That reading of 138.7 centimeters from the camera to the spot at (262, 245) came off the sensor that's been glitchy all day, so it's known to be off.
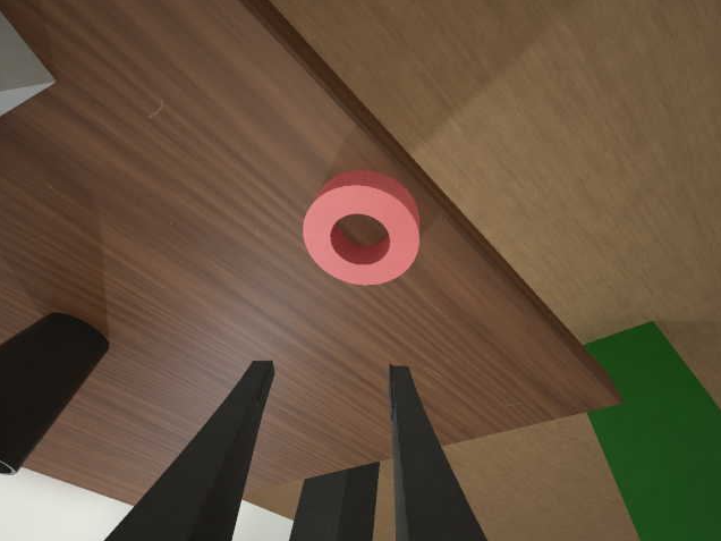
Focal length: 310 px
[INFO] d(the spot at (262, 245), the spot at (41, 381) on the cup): 22.3 centimeters
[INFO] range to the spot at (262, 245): 20 centimeters
